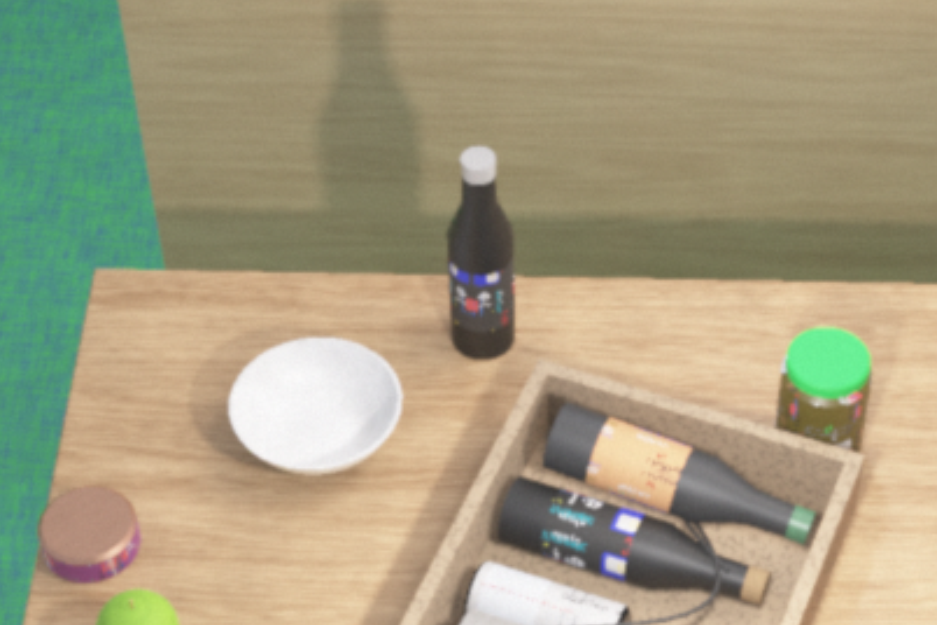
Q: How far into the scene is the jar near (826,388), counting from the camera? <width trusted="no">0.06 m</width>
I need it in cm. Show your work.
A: Actual size ≈ 7.4 cm
Edge pixels: (781, 380), (867, 393)
Size in the image = √((867 − 781)² + (393 − 380)²) = 87 px
Focal length ≈ 2390 px
Distance from the camera = focal length × actual size / size in the image = 2390 × 7.4 / 87 = 203.3 cm
